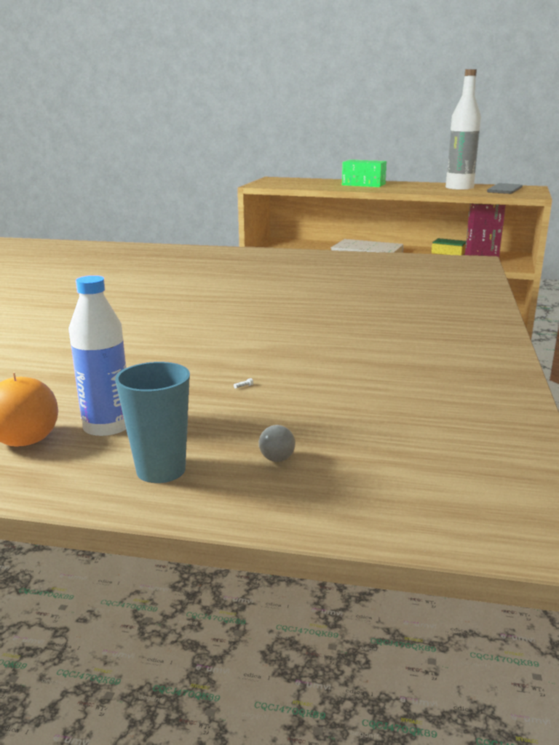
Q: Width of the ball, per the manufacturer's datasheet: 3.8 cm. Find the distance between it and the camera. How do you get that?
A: Actual size ≈ 3.8 cm (your figure)
Endpoints: (259, 443), (295, 443)
Size in the image = 295 − 259 = 36 px
Focal length ≈ 680 px
Distance from the camera = focal length × actual size / size in the image = 680 × 3.8 / 36 = 71.8 cm
